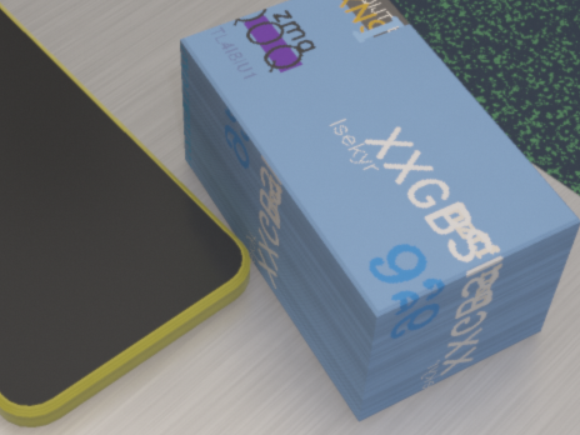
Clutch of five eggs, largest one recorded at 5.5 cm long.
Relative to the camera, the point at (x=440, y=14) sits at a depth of 136.1 cm.
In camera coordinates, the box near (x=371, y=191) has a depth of 27.4 cm.
